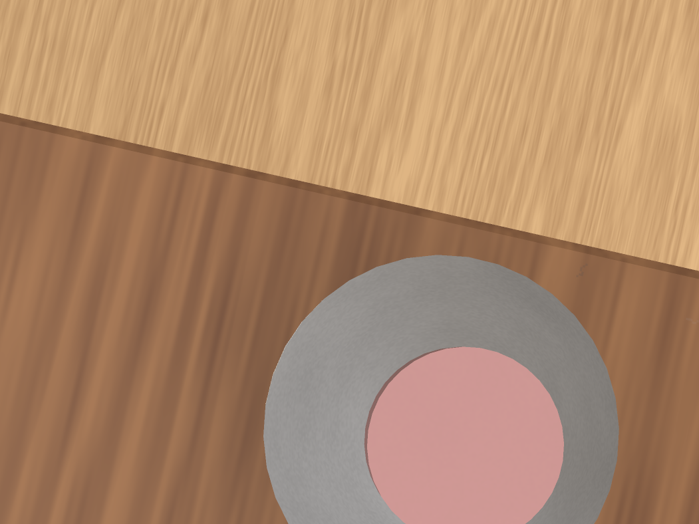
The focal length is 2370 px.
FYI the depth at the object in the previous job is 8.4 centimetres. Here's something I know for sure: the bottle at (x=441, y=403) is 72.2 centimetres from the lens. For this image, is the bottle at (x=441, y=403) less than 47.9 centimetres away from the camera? no
